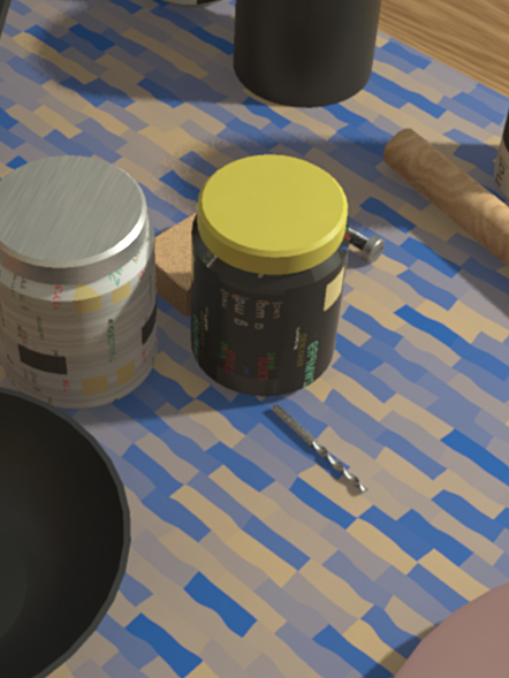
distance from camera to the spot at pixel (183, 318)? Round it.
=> 27 inches
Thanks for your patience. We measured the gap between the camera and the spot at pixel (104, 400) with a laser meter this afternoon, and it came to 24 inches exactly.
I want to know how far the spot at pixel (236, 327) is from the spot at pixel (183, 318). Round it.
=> 3 inches
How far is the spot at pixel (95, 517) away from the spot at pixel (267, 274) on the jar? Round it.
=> 5 inches
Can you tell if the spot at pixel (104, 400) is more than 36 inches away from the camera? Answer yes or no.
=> no
